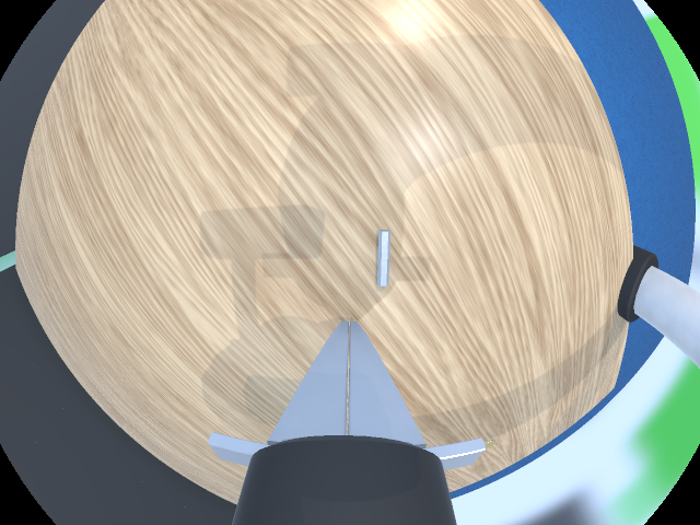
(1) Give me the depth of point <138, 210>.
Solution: roughly 13.8 cm
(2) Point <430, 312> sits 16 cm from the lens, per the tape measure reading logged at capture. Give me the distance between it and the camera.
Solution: 16 cm
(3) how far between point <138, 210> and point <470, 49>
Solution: roughly 26.4 cm
